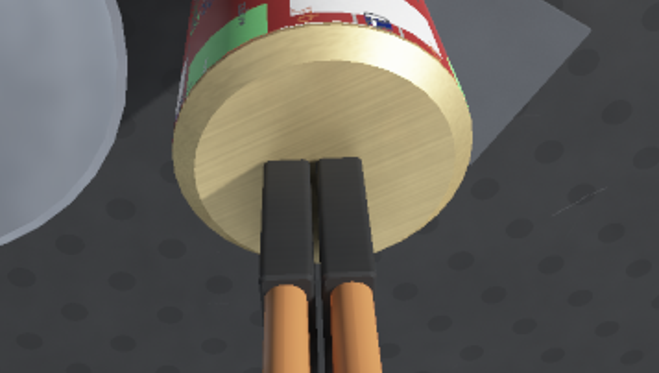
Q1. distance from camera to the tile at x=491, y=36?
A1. About 267 millimeters

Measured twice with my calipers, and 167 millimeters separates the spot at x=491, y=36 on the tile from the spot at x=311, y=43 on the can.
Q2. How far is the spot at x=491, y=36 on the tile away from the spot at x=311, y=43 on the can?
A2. 167 millimeters

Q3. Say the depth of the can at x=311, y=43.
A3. About 115 millimeters

